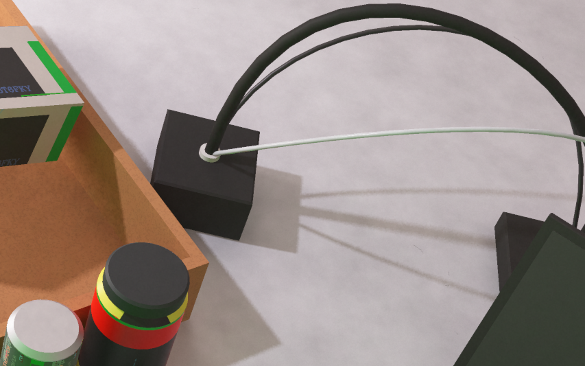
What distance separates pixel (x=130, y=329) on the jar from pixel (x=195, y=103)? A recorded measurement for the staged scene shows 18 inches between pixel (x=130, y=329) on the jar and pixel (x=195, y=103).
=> 18 inches.
